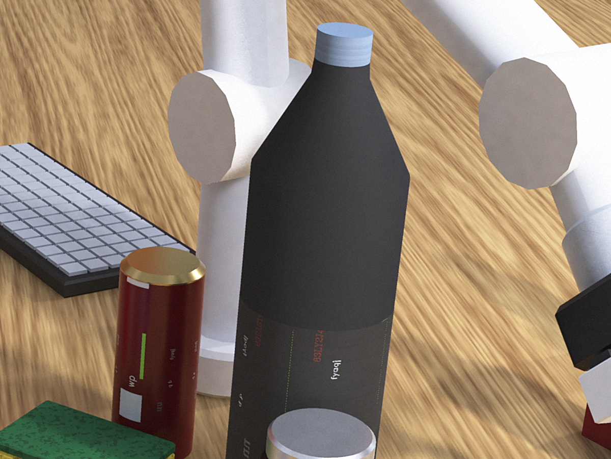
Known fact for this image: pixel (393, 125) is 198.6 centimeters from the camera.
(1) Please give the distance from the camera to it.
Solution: 198.6 centimeters.
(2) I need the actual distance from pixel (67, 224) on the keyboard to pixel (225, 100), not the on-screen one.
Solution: 39.1 centimeters.
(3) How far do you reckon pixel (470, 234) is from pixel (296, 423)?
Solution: 70.4 centimeters.
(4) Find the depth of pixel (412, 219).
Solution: 169.5 centimeters.
